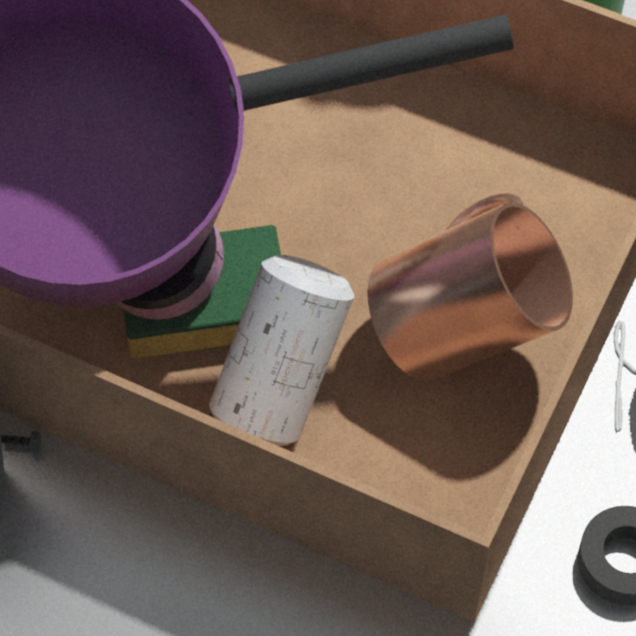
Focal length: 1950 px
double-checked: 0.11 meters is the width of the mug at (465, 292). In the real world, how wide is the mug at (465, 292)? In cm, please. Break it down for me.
Actual size = 11.0 cm (your figure)
There's nothing to calculate: the width is 11.0 cm.
